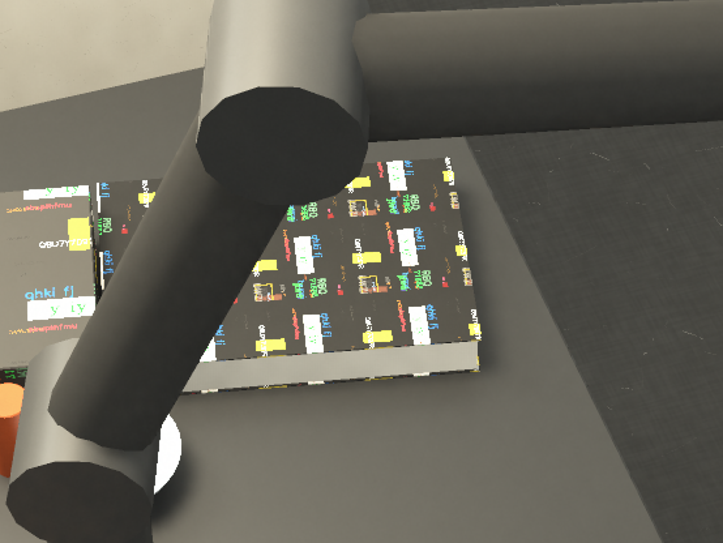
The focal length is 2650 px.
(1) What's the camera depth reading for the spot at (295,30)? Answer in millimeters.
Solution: 1091
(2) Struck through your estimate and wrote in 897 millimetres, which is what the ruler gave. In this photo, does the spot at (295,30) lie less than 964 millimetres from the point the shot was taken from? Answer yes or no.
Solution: yes
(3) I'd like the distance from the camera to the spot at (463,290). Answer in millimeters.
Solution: 1299
